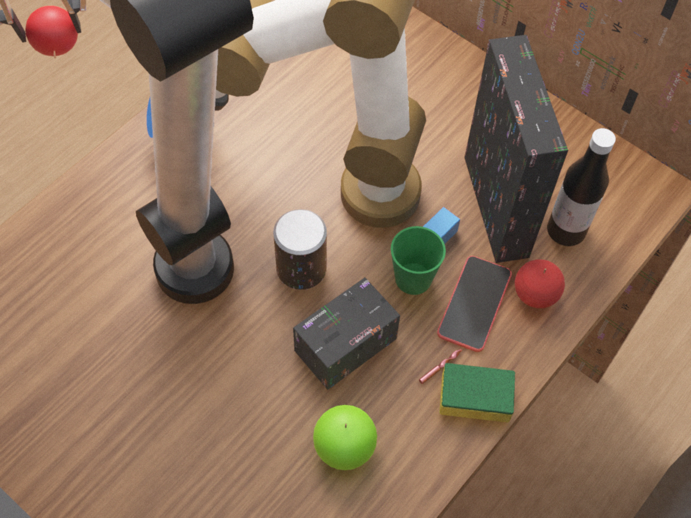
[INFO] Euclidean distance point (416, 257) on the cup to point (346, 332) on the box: 8 in.
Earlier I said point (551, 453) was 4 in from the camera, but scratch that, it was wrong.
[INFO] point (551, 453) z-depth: 90 in.
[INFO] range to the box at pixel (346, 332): 52 in.
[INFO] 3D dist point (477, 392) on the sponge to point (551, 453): 40 in.
